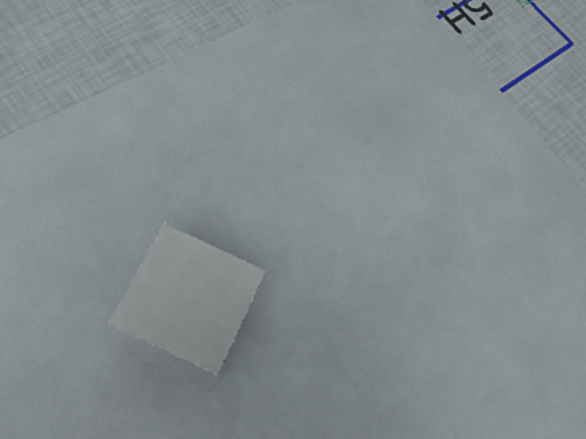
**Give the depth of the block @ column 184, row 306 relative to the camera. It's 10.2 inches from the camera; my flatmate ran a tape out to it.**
10.2 inches.

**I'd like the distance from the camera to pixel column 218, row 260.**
10.6 inches.

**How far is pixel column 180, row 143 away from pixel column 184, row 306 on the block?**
Straight line: 4.3 inches.

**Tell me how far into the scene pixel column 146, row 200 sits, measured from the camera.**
It's 12.7 inches away.

